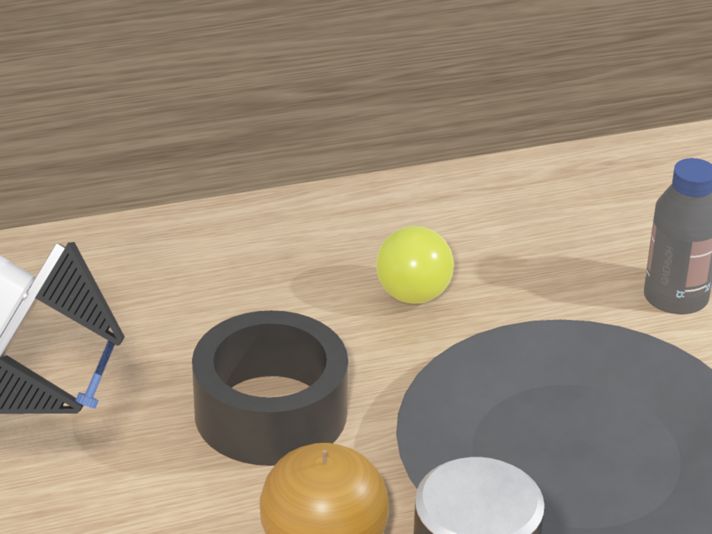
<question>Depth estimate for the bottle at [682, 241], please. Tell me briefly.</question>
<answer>The camera is separated from the bottle at [682, 241] by 136 cm.</answer>
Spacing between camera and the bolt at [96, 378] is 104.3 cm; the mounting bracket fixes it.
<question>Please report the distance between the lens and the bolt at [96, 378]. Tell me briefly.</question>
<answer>Seen from the camera, the bolt at [96, 378] lies at a depth of 104.3 cm.</answer>
